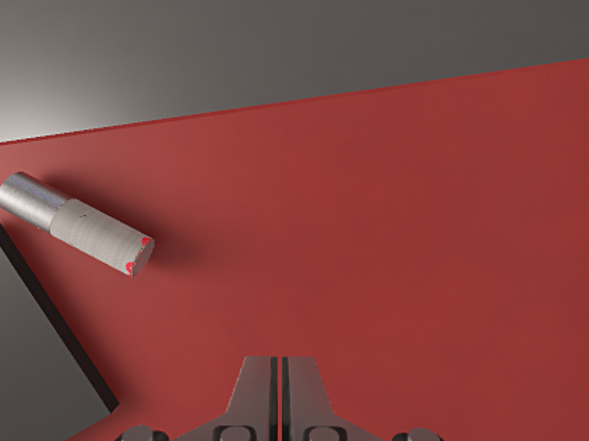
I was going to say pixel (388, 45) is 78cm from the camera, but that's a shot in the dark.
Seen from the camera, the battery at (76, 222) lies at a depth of 17.3cm.
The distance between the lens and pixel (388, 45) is 105.1cm.
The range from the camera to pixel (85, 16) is 108.6cm.
